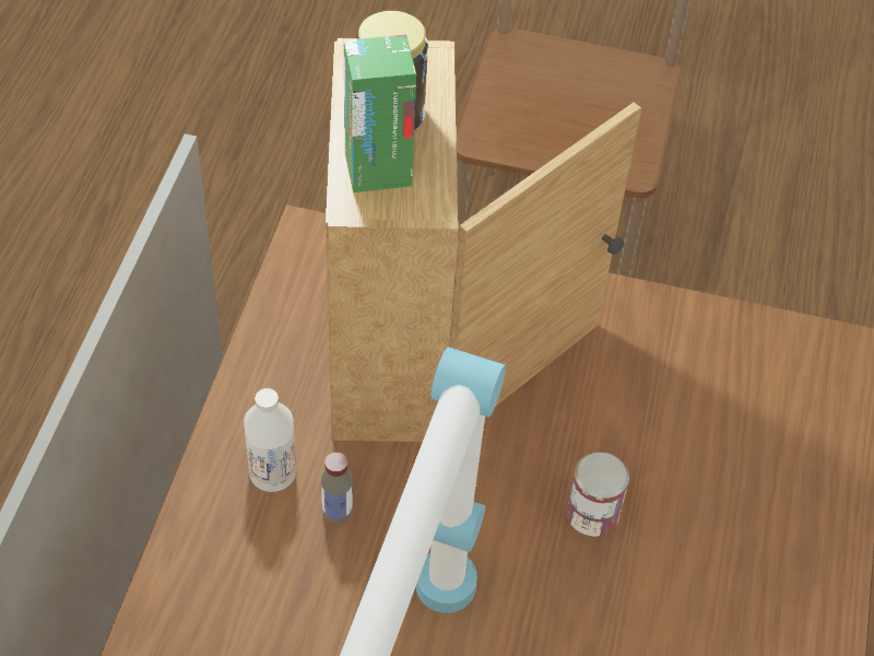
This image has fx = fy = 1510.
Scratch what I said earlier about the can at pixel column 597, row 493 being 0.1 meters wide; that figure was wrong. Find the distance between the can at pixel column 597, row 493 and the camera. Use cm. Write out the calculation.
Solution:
True size ≈ 7.2 cm
Endpoints: (571, 487), (623, 500)
Size in pixels = sqrt((623 - 571)^2 + (500 - 487)^2) = 54 px
Depth = focal length * true size / size in pixels = 1510 * 7.2 / 54 = 201.3 cm
